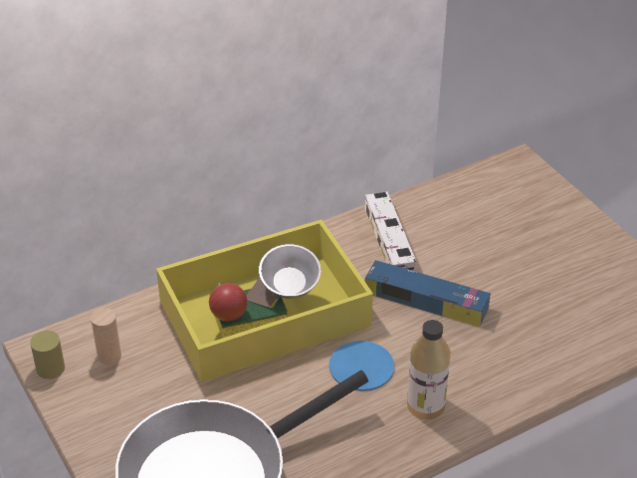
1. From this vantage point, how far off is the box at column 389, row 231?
Approx. 7.2 ft.
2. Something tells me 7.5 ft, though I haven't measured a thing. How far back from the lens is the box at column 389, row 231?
Approx. 7.2 ft.
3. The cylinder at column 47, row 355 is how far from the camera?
Approx. 6.4 ft.
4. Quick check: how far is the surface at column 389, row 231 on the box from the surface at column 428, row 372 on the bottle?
Approx. 1.3 ft.
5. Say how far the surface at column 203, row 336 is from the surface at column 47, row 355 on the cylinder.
Approx. 0.8 ft.
